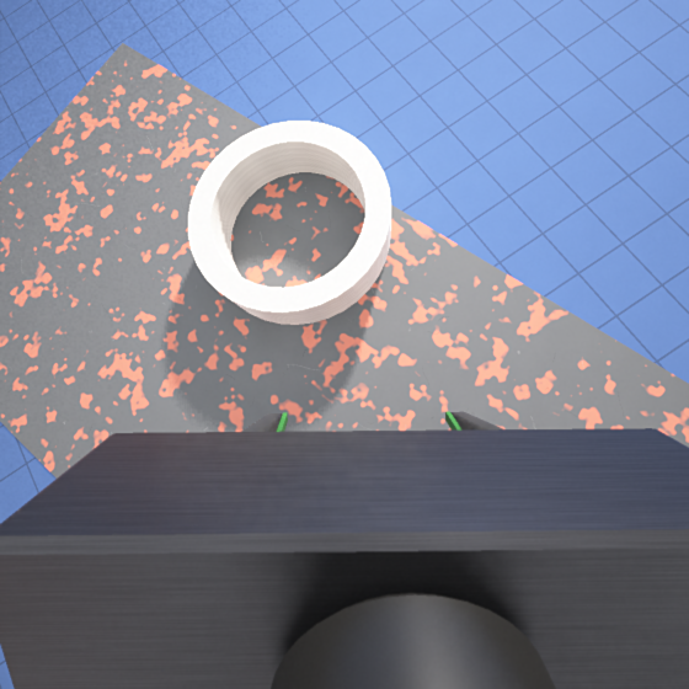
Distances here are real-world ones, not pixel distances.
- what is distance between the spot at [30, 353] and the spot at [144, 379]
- About 71 millimeters.
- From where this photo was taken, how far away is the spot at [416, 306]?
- I'd say 185 millimeters.
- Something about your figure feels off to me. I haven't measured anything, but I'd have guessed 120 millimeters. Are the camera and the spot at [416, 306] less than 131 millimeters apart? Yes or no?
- No
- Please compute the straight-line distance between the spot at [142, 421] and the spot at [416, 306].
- About 152 millimeters.
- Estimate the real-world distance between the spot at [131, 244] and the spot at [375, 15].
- It's about 198 millimeters.
